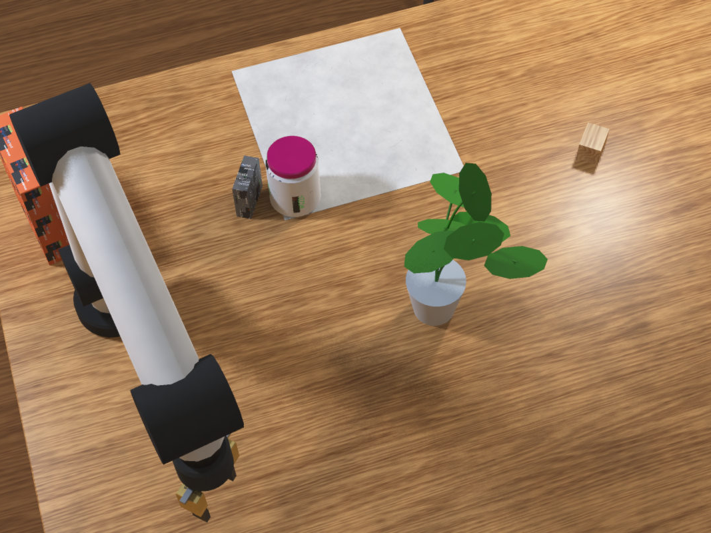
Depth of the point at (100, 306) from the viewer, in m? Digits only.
2
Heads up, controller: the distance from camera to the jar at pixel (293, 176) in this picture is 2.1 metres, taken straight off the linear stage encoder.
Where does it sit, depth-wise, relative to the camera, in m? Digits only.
2.1
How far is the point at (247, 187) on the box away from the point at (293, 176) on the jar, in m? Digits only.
0.1
